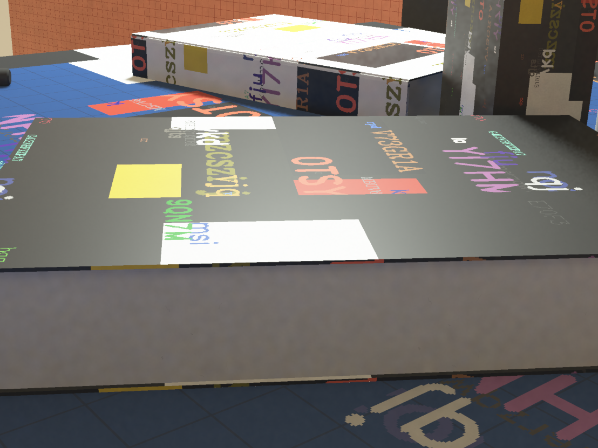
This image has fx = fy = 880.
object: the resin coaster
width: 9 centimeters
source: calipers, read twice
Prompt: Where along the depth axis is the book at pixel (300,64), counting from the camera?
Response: approx. 47.7 centimeters

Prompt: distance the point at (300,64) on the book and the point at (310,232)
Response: approx. 27.1 centimeters

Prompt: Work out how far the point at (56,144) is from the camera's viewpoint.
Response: approx. 29.1 centimeters

